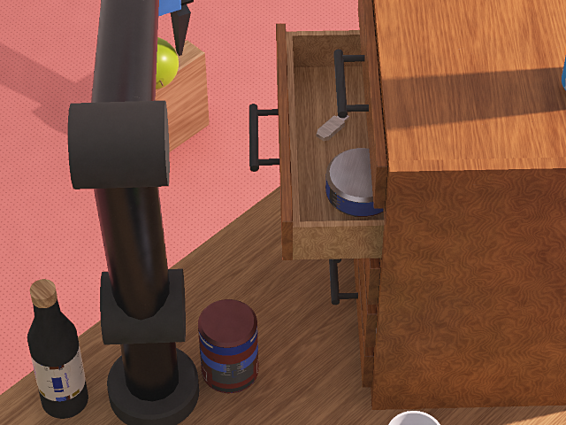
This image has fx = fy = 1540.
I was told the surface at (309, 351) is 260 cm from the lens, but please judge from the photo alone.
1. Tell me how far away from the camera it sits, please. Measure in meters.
2.02 metres
